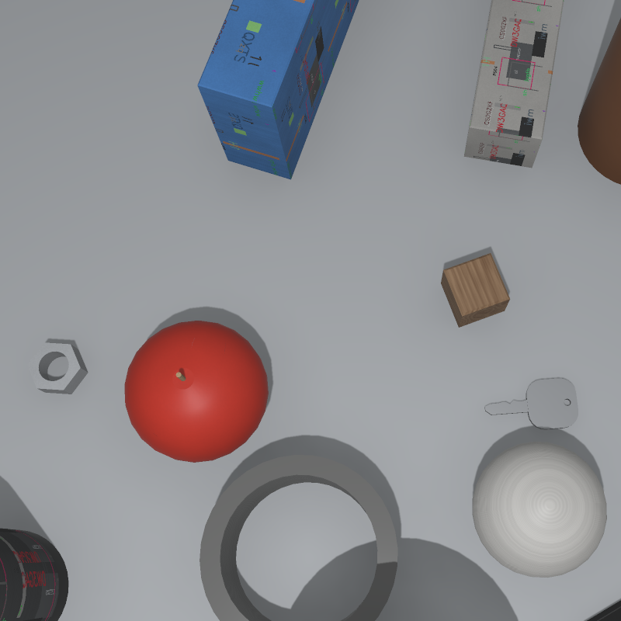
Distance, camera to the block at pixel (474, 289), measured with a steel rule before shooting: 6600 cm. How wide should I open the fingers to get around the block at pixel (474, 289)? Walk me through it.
6600 cm can't be right, so I'll go by the picture.
Distance from the camera: about 50.1 cm
Edges: (448, 300), (501, 279)
Apparent span = sqrt((501 - 448)^2 + (300 - 279)^2) = 57 px
Focal length: about 920 px
Real span = distance from the camera * apparent span / focal length = 50.1 * 57 / 920 = 3.1 cm
